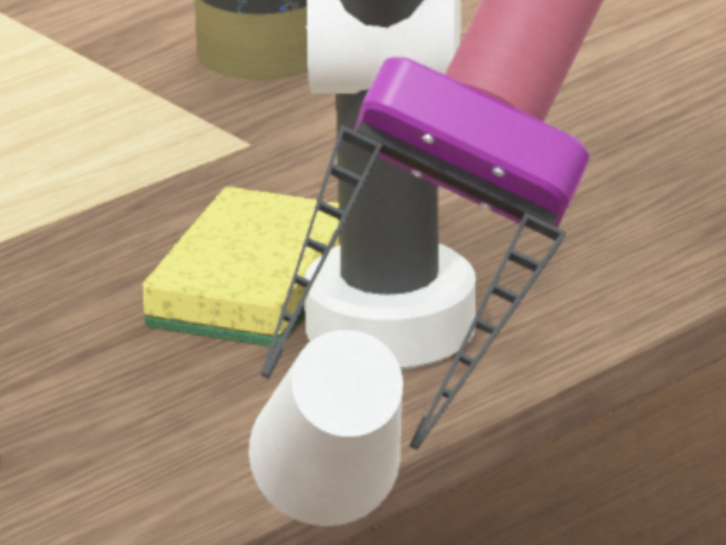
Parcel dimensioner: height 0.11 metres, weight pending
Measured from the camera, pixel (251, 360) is 2.54 metres away.
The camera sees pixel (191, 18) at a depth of 2.89 metres.
